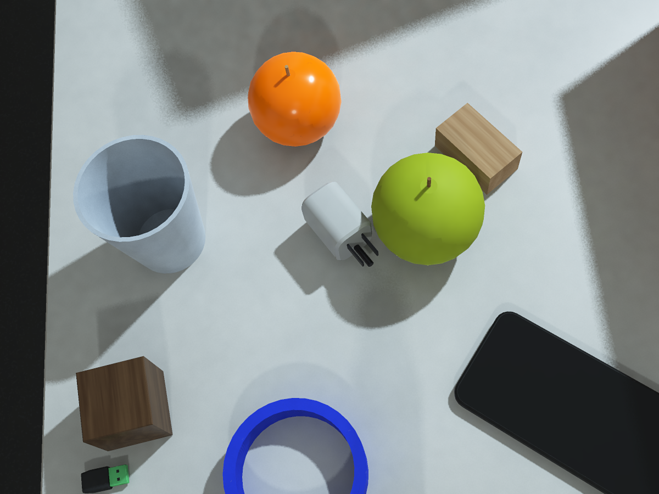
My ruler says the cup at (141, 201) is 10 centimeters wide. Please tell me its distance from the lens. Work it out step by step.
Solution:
Real span = 10.0 cm, as given
Endpoints: (86, 160), (205, 235)
Apparent span = √((205 - 86)² + (235 - 160)²) = 141 px
Focal length ≈ 780 px
Distance from the camera = focal length · real span / apparent span = 780 · 10.0 / 141 = 55.3 cm
